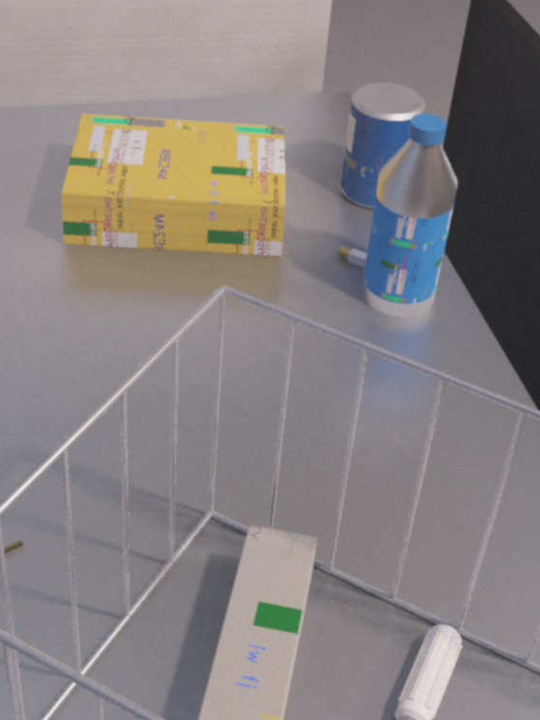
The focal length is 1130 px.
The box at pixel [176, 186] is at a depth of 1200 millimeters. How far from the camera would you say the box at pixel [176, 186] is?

1200 millimeters

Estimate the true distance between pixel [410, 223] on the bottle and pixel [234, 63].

654 millimeters

